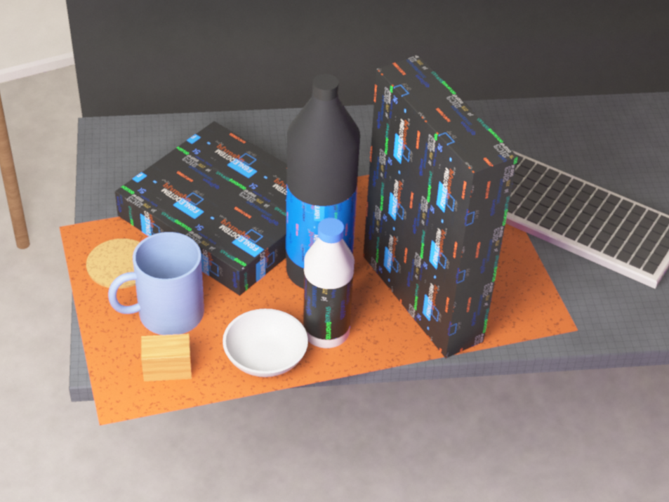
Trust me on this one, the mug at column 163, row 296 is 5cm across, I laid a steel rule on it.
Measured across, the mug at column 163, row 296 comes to 5cm.
